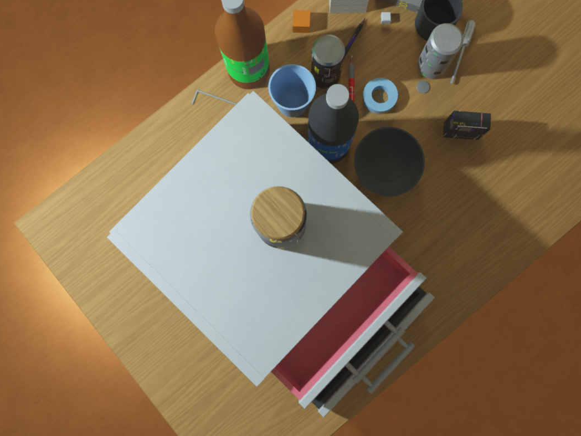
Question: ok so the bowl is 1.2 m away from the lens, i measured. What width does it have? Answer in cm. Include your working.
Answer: Distance: about 120.0 cm (from the question)
Edge pixels: (354, 161), (424, 161)
Span in pixels = 424 - 354 = 70 px
Focal length: about 690 px
Actual span = distance * span in pixels / focal length = 120.0 * 70 / 690 = 12.2 cm
